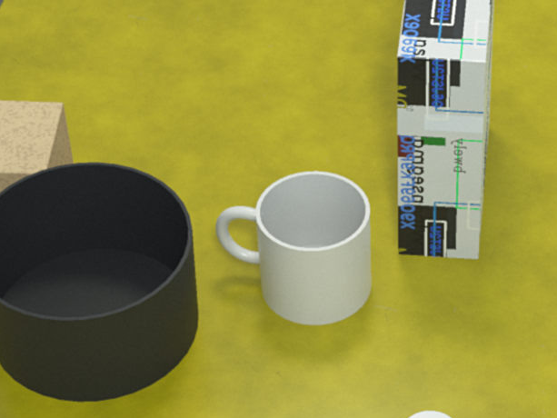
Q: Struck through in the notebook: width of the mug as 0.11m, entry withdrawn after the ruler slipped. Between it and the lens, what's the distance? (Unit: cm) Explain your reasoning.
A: Physical size ≈ 9.9 cm
Endpoints: (261, 277), (369, 217)
Size in the image = √((369 - 261)² + (277 - 217)²) = 124 px
Focal length ≈ 2010 px
Depth = focal length × physical size / size in the image = 2010 × 9.9 / 124 = 160.5 cm
